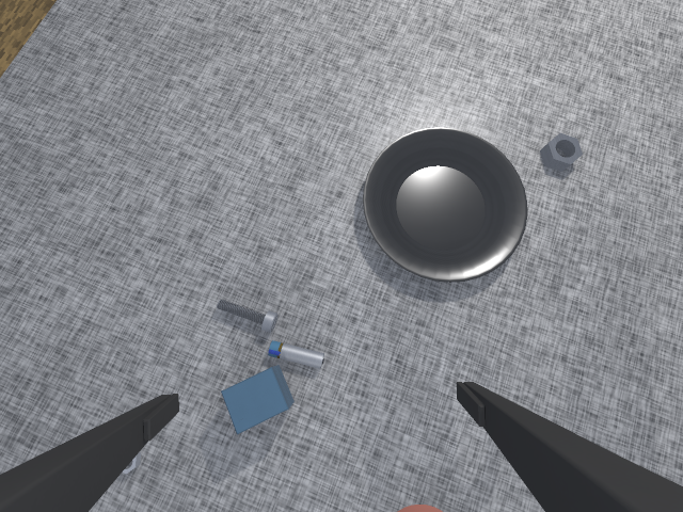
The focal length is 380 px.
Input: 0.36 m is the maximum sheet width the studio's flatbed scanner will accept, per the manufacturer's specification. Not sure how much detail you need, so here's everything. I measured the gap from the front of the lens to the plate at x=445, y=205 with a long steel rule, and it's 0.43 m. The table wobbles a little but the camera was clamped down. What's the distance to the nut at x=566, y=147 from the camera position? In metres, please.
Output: 0.446 m
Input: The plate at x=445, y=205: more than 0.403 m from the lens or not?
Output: yep
